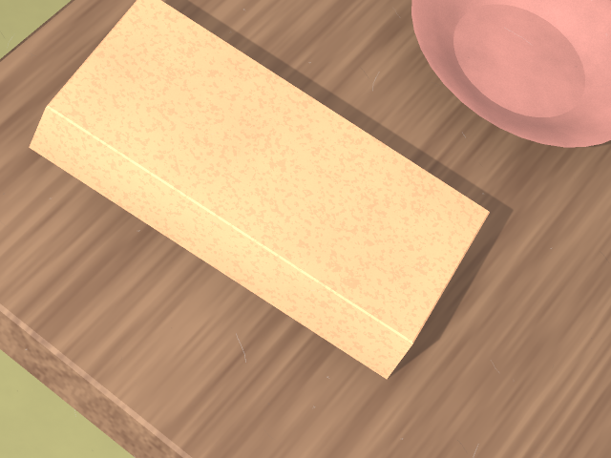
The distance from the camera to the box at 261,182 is 107 centimetres.
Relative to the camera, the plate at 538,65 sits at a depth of 124 centimetres.
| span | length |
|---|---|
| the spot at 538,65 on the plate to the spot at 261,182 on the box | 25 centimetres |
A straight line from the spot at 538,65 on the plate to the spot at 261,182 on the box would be 25 centimetres long.
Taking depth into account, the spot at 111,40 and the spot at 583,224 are 30 centimetres apart.
